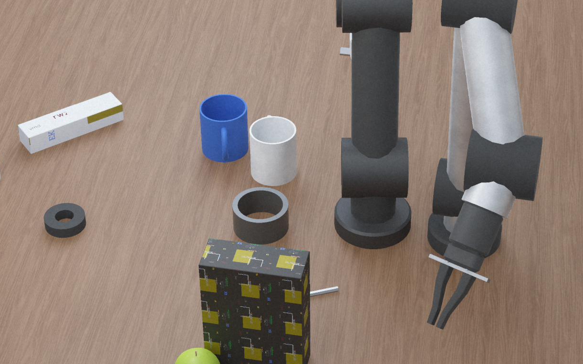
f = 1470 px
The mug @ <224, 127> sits 2.6 m from the camera.
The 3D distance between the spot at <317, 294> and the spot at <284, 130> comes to 0.4 m.
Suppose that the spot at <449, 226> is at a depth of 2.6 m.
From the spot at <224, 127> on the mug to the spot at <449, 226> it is 0.5 m.
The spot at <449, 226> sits 2.6 m from the camera.
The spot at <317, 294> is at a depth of 2.5 m.
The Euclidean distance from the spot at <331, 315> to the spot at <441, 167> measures 0.3 m.
